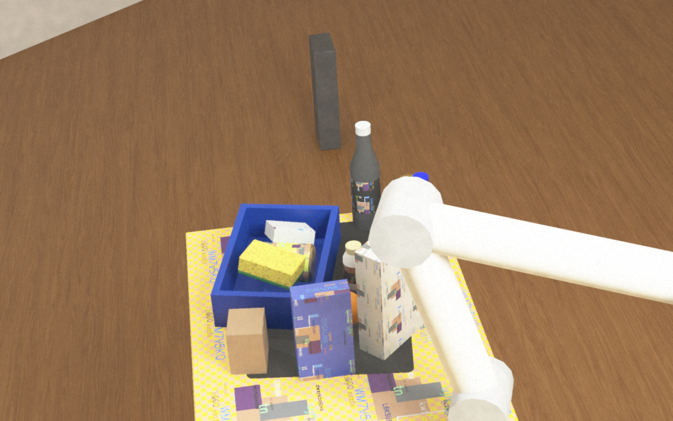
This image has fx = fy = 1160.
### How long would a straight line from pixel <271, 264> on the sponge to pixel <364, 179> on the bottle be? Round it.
Measured in 3D, the distance from pixel <271, 264> on the sponge to pixel <364, 179> on the bottle is 0.3 m.

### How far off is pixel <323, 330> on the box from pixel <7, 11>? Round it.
A string stretched from pixel <323, 330> on the box to pixel <7, 11> would measure 3.7 m.

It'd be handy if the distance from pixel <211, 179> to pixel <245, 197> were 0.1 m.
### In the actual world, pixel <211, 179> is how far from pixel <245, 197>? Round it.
Pixel <211, 179> and pixel <245, 197> are 0.2 m apart.

